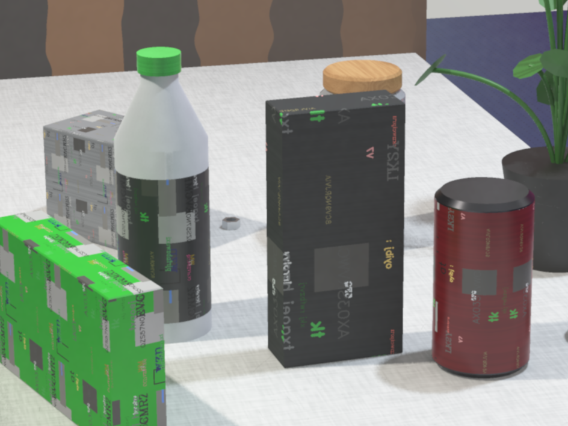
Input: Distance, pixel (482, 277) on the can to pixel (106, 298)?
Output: about 0.26 meters
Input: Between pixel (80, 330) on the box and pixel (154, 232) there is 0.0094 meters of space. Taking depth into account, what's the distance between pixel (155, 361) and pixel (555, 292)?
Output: about 0.39 meters
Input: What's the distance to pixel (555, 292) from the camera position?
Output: about 1.55 meters
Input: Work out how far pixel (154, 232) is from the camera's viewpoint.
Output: about 1.43 meters
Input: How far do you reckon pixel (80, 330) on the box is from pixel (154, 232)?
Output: Roughly 0.15 meters. The 0.0094 meters figure must have the wrong number or unit.
